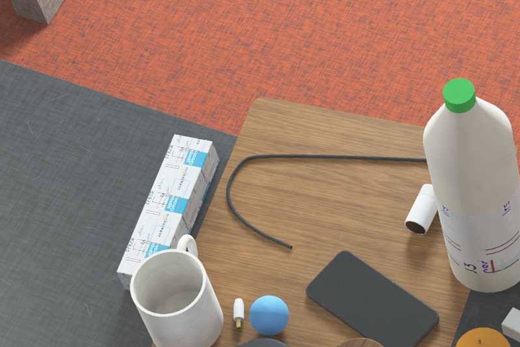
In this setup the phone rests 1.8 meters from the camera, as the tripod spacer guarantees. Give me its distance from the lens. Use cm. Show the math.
Depth ≈ 180.0 cm (given)
Answer: 180.0 cm
